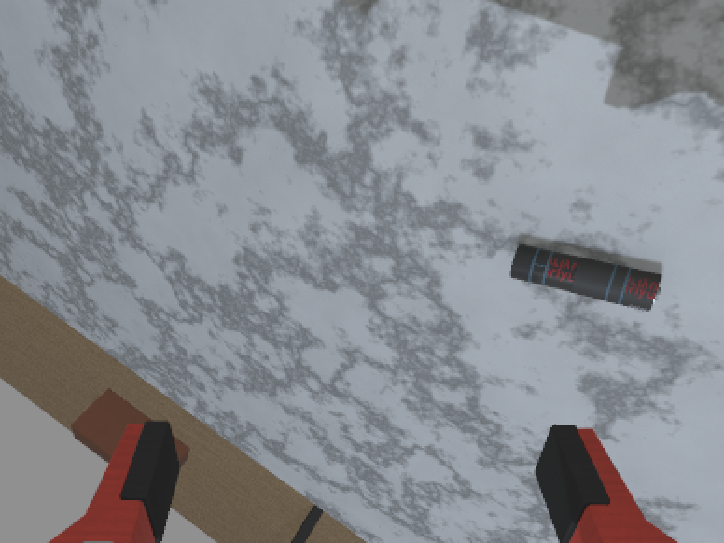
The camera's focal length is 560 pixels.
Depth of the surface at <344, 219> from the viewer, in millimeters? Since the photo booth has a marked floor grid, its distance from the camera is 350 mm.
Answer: 350 mm
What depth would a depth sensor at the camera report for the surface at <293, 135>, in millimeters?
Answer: Approx. 328 mm
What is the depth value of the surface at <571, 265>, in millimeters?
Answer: Approx. 277 mm
